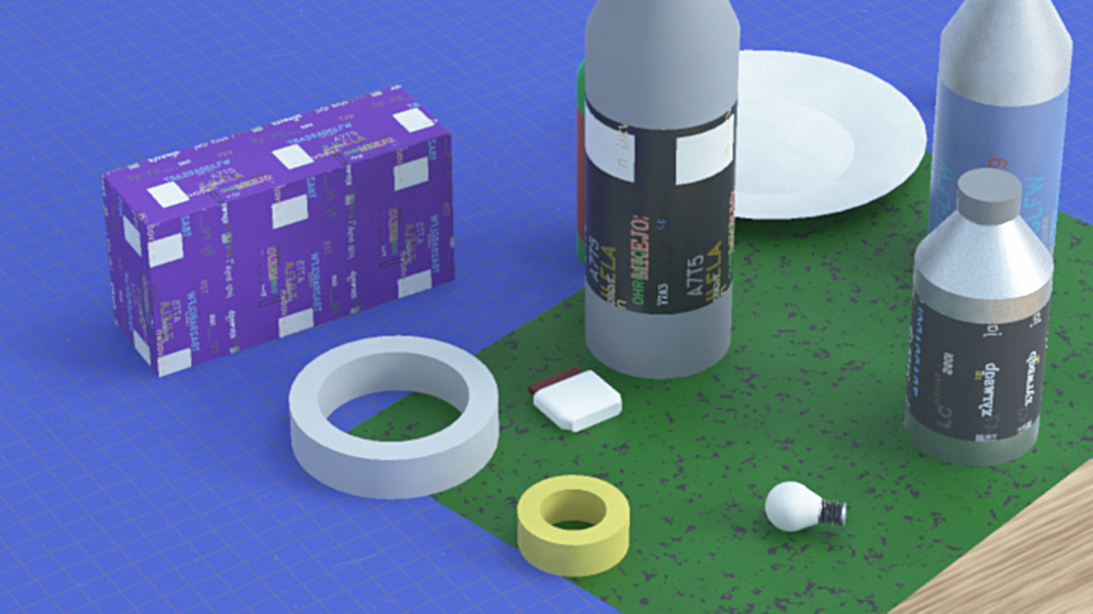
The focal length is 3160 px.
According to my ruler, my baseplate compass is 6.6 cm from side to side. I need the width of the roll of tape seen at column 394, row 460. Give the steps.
Distance ≈ 155.9 cm
Endpoints: (291, 417), (497, 417)
Apparent size = 497 - 291 = 206 px
Actual size = distance · apparent size / focal length = 155.9 · 206 / 3160 = 10.2 cm
